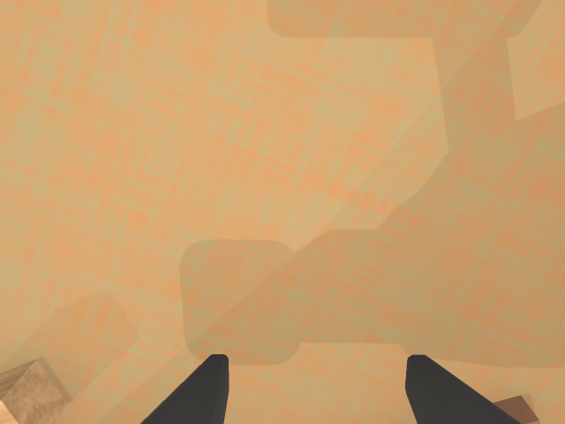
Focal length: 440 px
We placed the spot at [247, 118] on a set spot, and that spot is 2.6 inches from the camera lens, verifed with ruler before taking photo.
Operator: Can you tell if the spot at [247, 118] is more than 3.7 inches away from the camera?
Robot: no
